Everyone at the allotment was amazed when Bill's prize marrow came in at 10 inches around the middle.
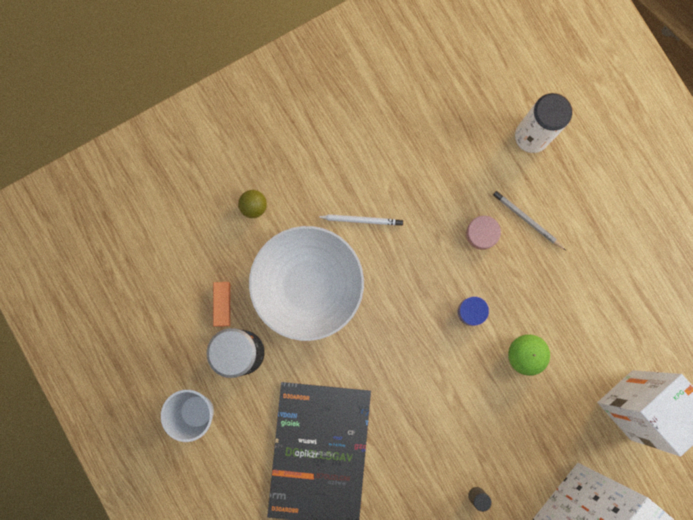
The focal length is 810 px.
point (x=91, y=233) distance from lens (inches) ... 48.1
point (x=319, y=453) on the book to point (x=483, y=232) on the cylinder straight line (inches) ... 15.8
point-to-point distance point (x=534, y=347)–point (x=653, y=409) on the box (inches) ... 7.4
